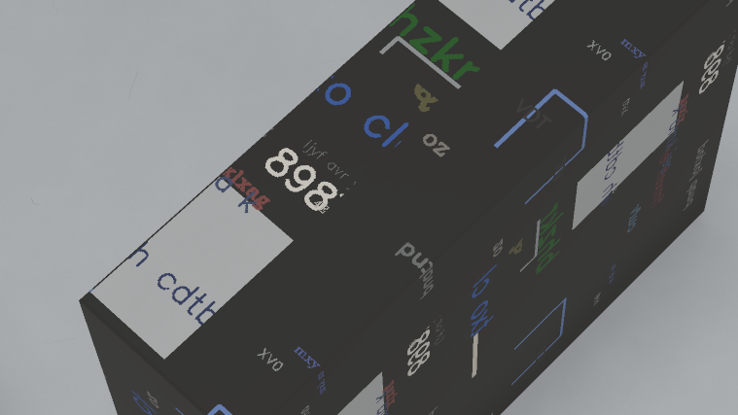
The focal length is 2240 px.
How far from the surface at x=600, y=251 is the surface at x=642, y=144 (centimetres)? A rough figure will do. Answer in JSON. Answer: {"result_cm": 5}
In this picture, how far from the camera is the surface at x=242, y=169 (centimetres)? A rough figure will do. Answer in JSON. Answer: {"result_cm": 57}
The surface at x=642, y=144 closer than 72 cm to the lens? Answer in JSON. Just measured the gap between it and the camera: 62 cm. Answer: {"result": true}
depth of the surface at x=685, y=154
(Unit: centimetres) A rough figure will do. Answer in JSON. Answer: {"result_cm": 66}
